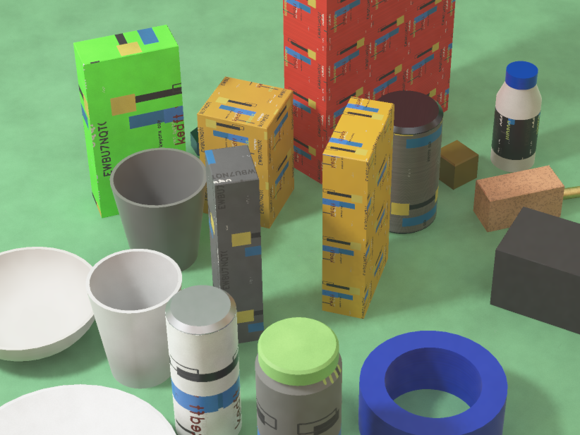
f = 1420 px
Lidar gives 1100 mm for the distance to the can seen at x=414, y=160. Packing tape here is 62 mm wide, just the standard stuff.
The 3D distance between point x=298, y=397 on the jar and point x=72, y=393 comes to 206 mm.
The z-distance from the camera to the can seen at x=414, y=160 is 1100 mm.
